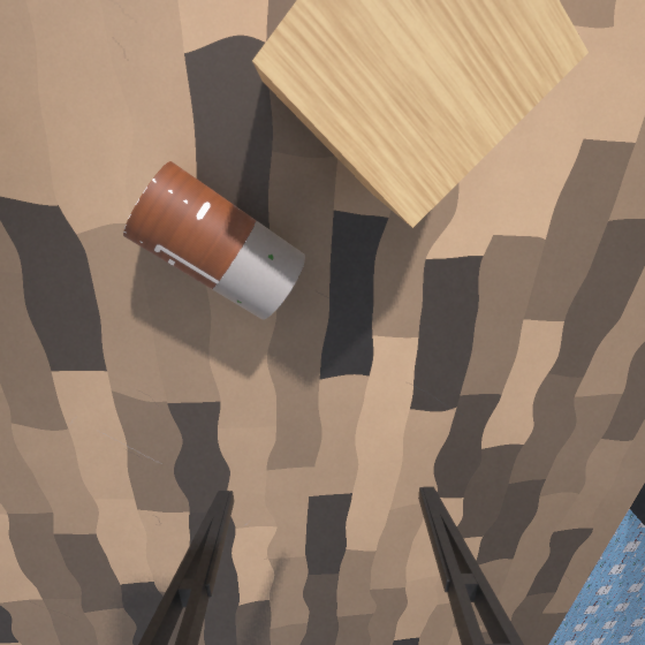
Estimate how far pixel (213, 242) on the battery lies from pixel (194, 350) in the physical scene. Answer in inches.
Approx. 2.9 inches.

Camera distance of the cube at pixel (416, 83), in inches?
Approx. 4 inches.

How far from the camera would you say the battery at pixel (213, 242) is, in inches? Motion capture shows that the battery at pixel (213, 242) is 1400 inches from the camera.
Roughly 5.6 inches. The 1400 inches figure must have the wrong number or unit.

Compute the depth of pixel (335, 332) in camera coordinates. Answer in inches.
Approx. 7.9 inches.

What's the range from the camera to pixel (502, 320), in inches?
Approx. 8.1 inches.

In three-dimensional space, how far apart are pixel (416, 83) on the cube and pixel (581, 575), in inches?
Approx. 15.7 inches.

